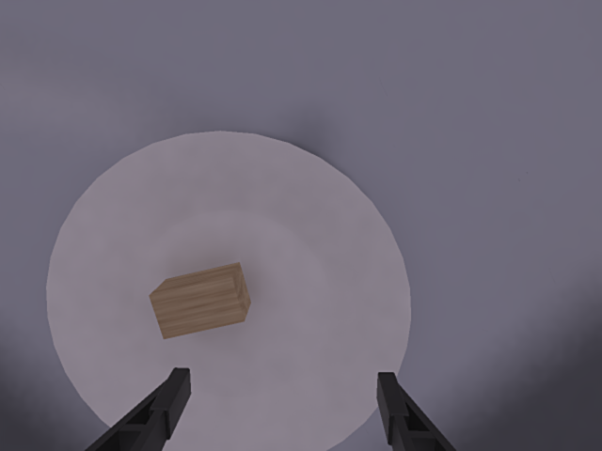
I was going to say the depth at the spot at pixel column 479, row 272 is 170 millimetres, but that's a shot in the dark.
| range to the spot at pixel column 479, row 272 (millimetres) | 288 |
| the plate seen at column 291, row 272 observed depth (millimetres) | 286 |
